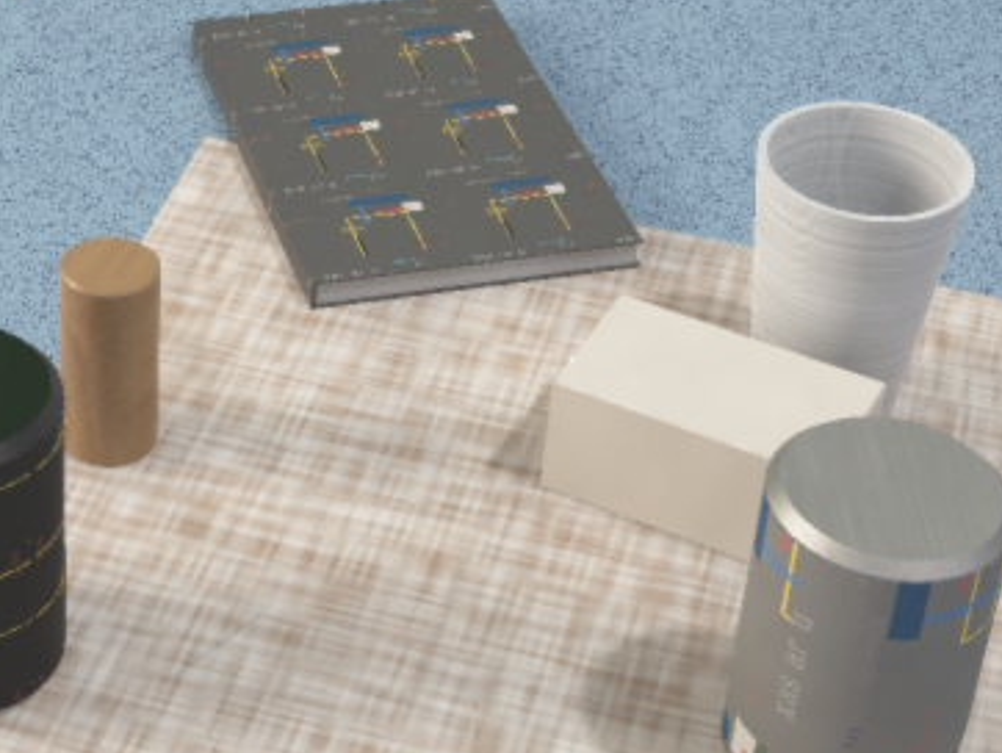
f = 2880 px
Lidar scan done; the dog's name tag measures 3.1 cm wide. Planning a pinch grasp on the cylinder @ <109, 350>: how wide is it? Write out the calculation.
Depth ≈ 99.6 cm
Edges: (62, 351), (159, 351)
Apparent span = 159 - 62 = 97 px
Real span = depth · apparent span / focal length = 99.6 · 97 / 2880 = 3.4 cm
